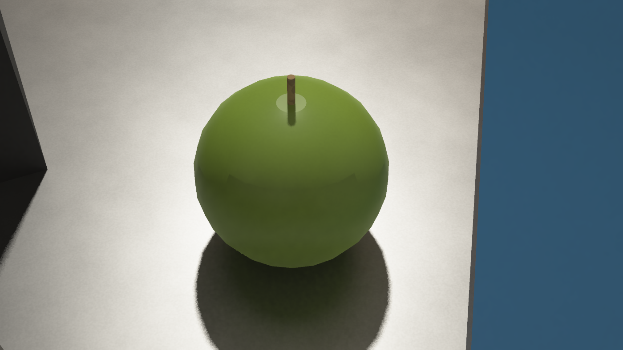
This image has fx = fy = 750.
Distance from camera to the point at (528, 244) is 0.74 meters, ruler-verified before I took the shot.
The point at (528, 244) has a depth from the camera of 0.74 meters.
